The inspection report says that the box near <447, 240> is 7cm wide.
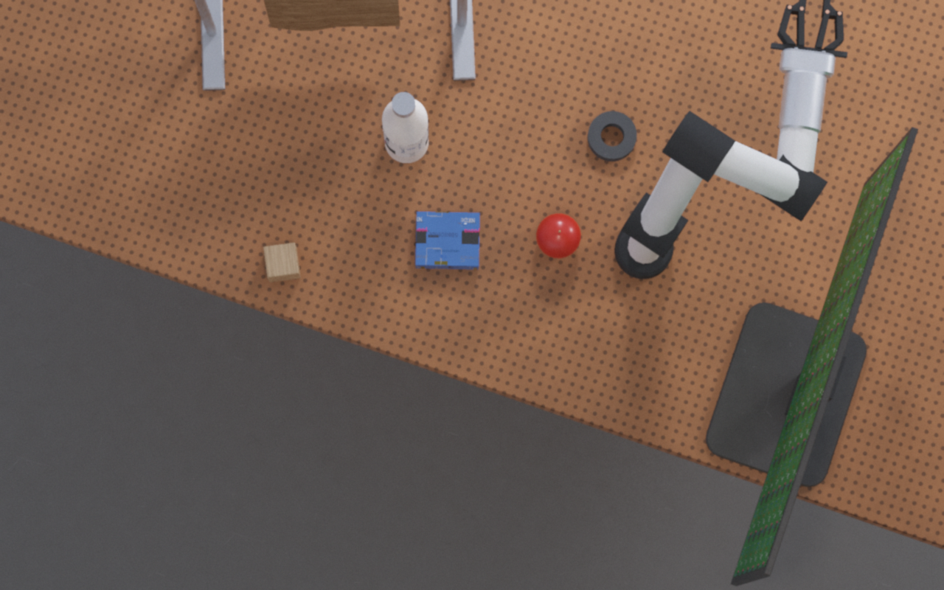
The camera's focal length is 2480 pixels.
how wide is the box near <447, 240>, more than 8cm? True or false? false
